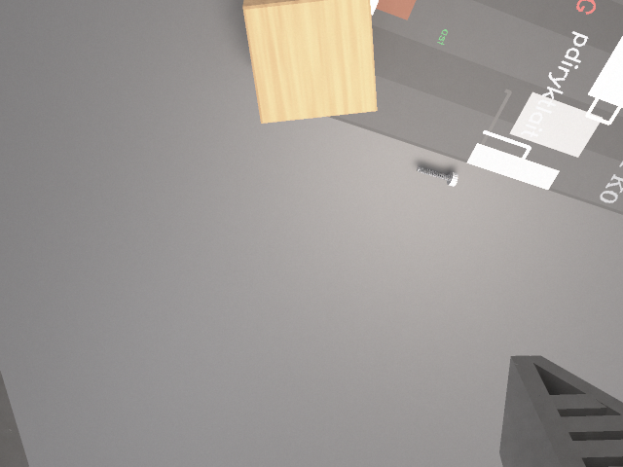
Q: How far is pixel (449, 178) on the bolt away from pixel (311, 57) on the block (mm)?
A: 118
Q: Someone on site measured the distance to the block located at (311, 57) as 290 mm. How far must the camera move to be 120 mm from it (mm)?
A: 170
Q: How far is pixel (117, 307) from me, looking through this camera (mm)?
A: 417
